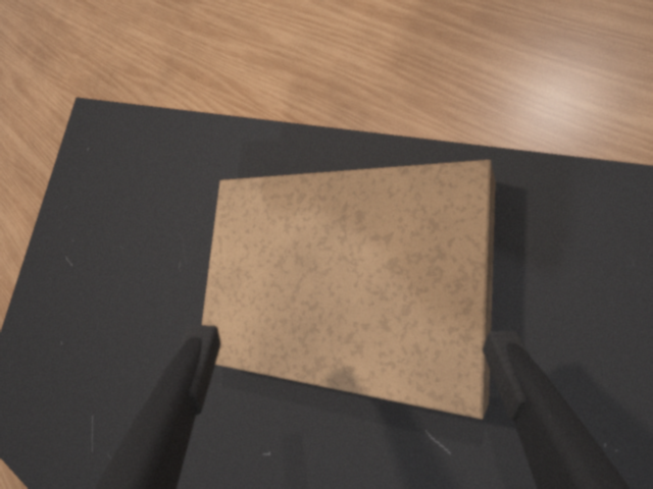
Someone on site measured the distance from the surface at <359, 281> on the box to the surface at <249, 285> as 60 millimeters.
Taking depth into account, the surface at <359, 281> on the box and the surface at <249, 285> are 60 millimeters apart.
